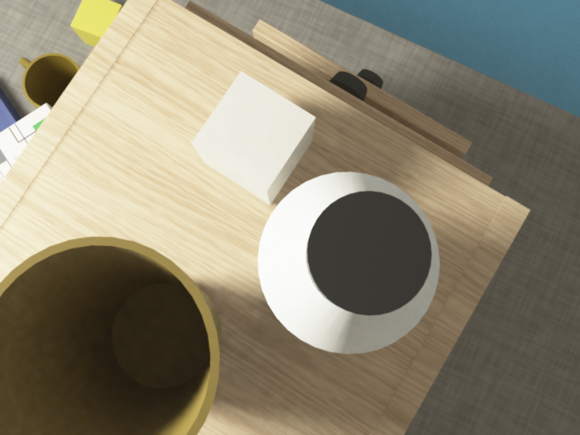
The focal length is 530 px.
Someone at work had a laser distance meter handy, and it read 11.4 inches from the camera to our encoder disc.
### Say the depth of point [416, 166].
11 inches

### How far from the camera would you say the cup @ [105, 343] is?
10.1 inches

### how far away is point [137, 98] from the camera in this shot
11.2 inches

